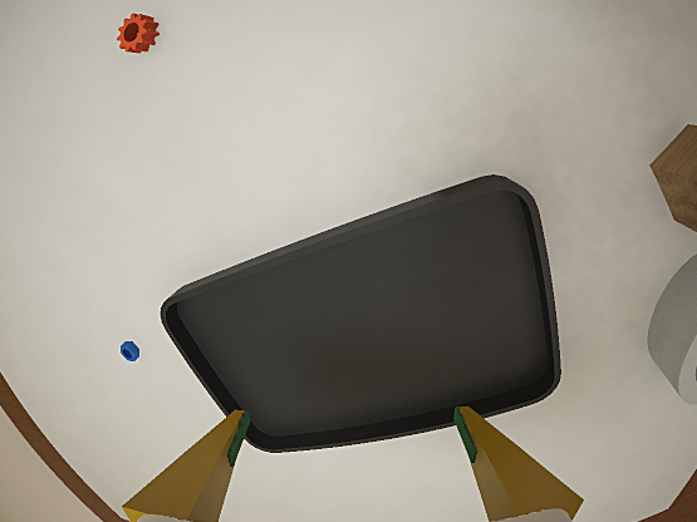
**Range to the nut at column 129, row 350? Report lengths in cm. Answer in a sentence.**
The nut at column 129, row 350 has a depth from the camera of 26 centimeters.

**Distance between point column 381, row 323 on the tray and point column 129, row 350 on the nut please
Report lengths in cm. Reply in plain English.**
Straight-line distance, point column 381, row 323 on the tray to point column 129, row 350 on the nut: 21.6 centimeters.

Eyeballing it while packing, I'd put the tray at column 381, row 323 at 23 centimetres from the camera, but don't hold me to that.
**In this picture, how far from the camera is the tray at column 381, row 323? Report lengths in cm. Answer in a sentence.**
The scene depth at the tray at column 381, row 323 is 21.8 centimeters.

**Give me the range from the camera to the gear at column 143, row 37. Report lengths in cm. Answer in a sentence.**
Along the camera's viewing axis, the gear at column 143, row 37 is 15.9 centimeters out.

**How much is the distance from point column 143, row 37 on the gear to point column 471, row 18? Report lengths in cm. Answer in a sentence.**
The segment joining point column 143, row 37 on the gear and point column 471, row 18 has a length of 18.5 centimeters.

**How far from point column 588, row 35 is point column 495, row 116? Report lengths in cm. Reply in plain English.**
Straight-line distance, point column 495, row 116 to point column 588, row 35: 7.8 centimeters.

